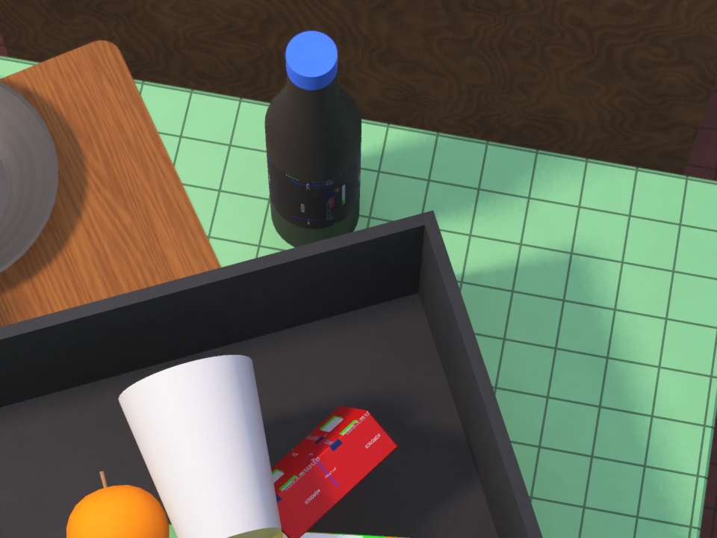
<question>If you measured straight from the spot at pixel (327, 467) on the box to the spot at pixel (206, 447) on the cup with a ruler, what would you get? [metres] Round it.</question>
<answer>0.1 meters.</answer>
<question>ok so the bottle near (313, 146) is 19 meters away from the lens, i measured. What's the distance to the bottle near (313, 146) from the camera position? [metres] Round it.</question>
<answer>It looks closer to 1.3 meters, so I'd double-check that 19 meters.</answer>
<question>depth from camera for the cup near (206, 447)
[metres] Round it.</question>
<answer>1.3 meters.</answer>
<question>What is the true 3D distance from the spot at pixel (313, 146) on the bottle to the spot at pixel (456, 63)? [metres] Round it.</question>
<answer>0.8 meters.</answer>
